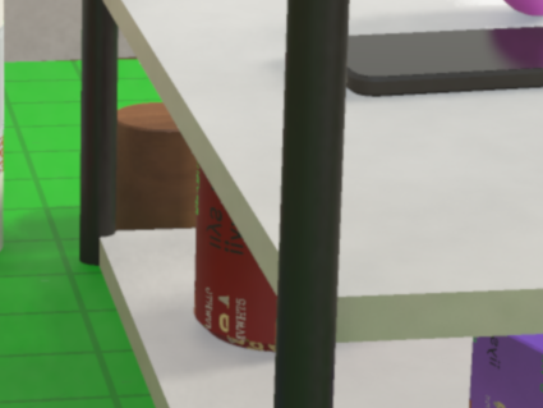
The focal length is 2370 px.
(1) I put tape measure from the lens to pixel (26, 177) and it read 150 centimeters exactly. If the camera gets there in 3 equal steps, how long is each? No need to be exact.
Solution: 50 centimeters
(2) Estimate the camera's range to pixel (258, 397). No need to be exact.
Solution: 112 centimeters
